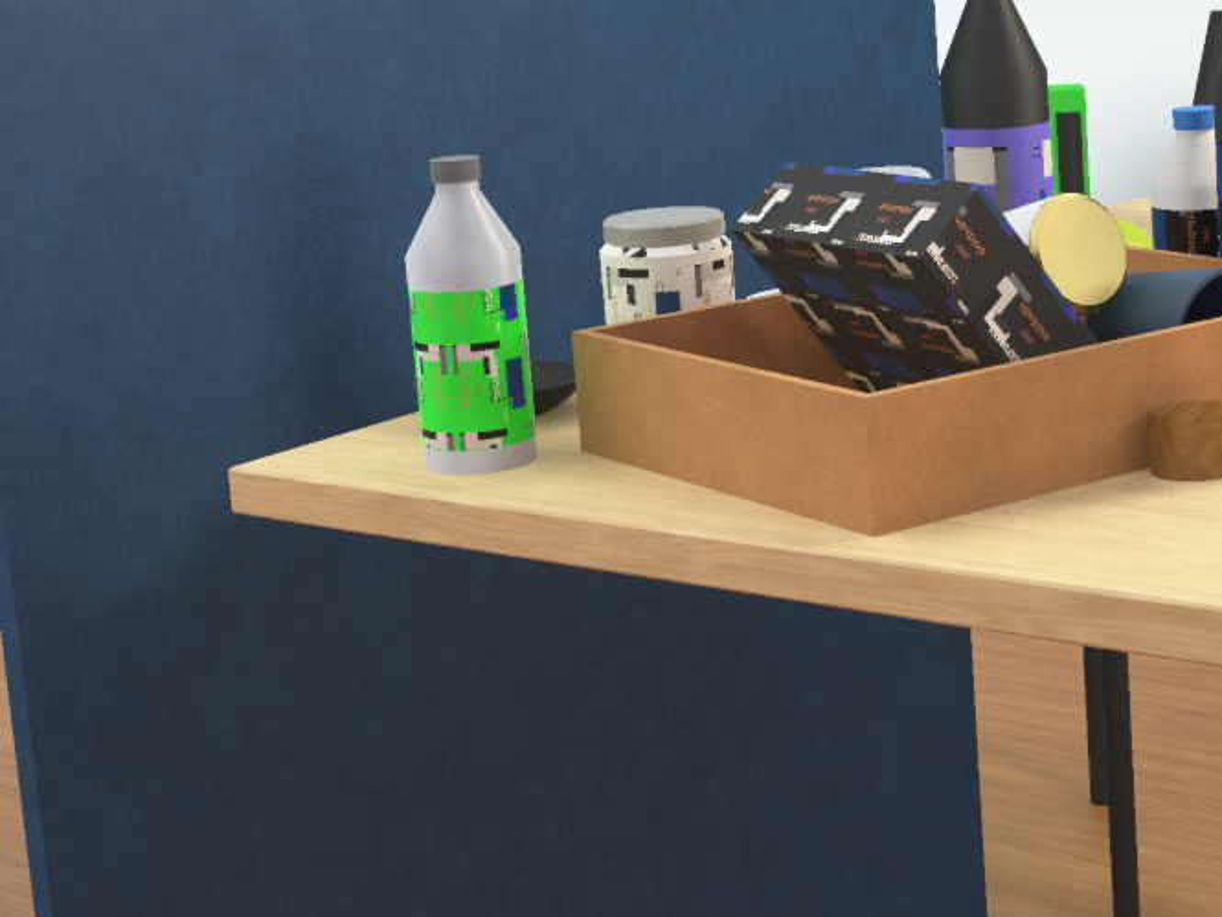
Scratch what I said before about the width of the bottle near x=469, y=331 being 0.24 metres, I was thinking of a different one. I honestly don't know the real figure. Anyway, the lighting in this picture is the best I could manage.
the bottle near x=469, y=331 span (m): 0.19
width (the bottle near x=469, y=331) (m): 0.07
